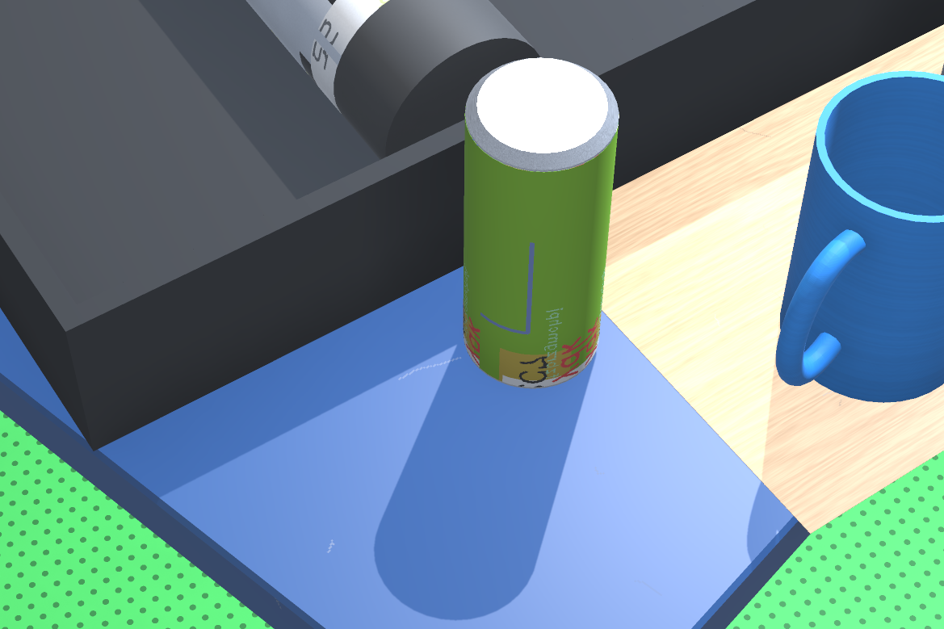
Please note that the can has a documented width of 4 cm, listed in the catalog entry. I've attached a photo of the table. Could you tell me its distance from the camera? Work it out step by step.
Real size = 4.0 cm (given)
Opposite edges: (463, 223), (609, 224)
Size in pixels = √((609 - 463)² + (224 - 223)²) = 146 px
Focal length ≈ 2140 px
Distance = focal length × real size / size in pixels = 2140 × 4.0 / 146 = 58.6 cm
